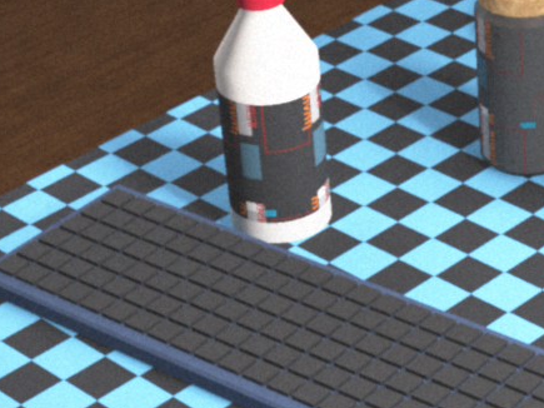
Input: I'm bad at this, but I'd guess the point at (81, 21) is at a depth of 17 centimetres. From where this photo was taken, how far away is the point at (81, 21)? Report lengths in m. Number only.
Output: 3.76
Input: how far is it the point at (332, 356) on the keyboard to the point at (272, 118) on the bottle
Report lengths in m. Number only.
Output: 0.17
